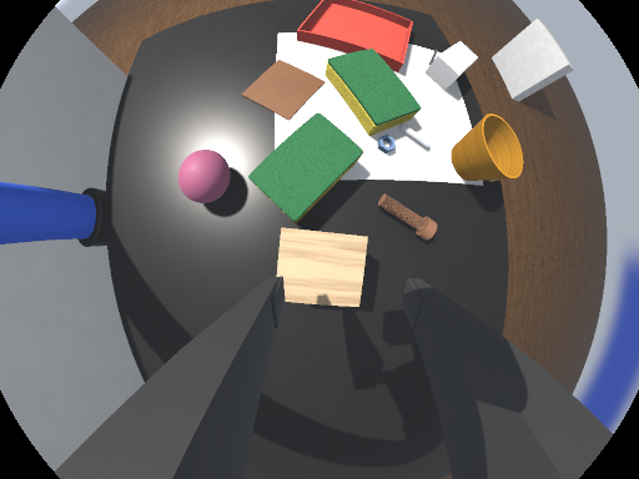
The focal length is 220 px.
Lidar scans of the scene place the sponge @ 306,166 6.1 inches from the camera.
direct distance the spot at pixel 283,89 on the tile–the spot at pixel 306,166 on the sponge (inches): 3.9
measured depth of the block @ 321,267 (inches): 5.1
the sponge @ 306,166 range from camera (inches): 6.1
